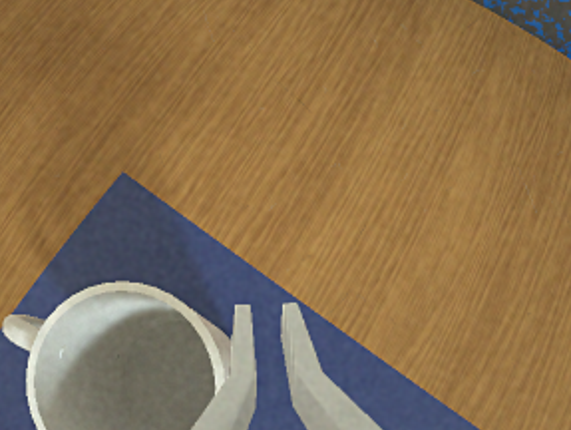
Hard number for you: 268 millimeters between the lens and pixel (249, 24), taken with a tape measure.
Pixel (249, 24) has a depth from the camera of 268 millimeters.
